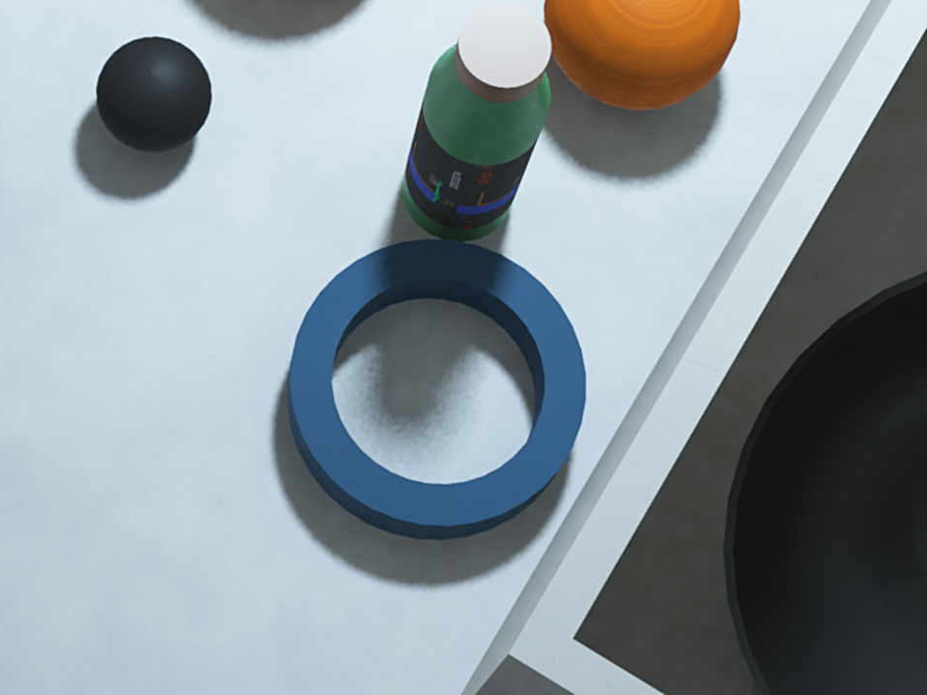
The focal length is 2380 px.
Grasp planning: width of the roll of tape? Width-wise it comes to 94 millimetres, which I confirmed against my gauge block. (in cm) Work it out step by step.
Actual size = 9.4 cm (given)
There's nothing to calculate: the width is 9.4 cm.
